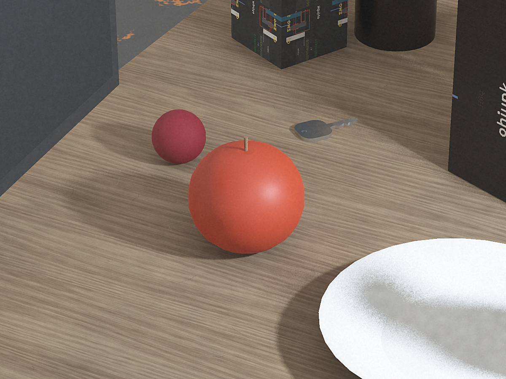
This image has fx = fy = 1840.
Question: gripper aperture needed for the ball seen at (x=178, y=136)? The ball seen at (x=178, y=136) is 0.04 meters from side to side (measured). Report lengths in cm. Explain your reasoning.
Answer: Actual span = 4.0 cm (as stated)
Answer: 4.0 cm
